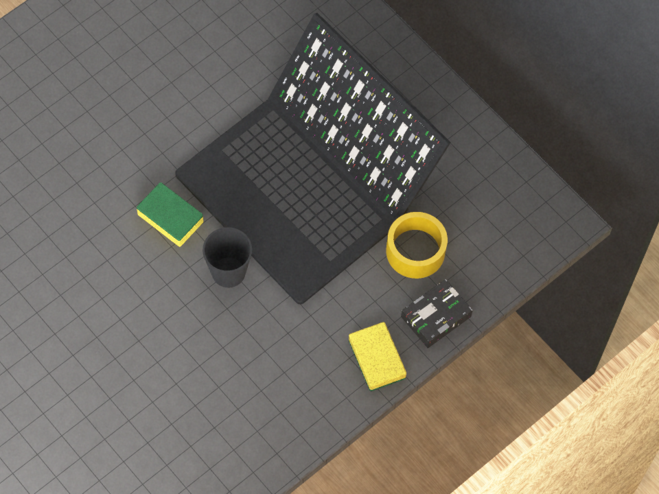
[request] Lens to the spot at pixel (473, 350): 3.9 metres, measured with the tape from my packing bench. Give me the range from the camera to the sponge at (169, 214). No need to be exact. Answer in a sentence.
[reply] The distance between the lens and the sponge at (169, 214) is 3 metres.
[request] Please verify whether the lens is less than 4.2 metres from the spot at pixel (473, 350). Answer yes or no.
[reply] yes
